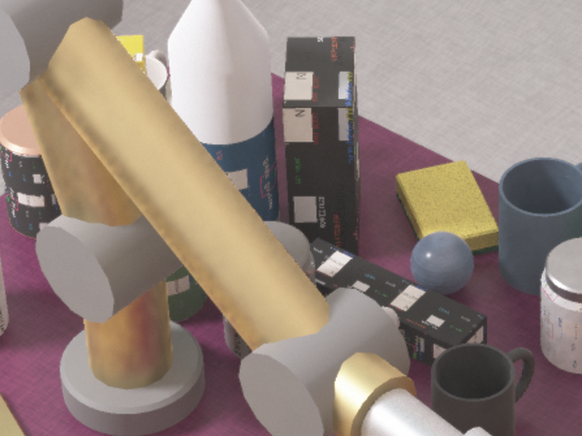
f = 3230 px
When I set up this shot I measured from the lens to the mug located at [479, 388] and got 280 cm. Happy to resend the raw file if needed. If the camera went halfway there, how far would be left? 140 cm
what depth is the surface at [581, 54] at 473 cm
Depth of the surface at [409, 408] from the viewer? 259 cm
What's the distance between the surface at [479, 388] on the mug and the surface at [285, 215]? 32 cm
